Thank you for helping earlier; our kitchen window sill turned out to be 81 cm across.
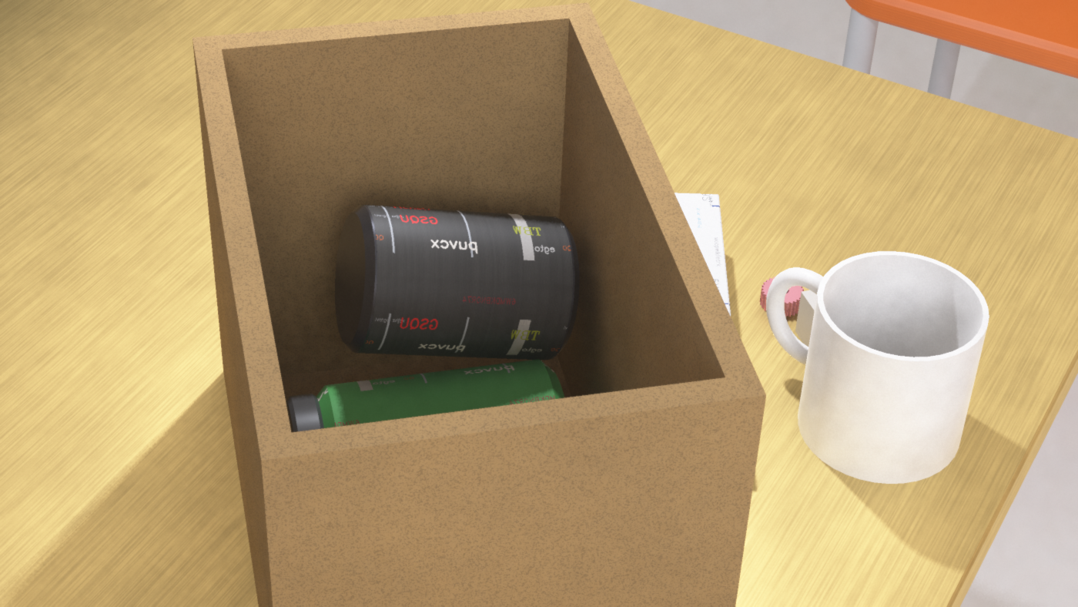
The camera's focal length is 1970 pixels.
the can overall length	12.4 cm.
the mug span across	9.8 cm.
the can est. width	7.2 cm.
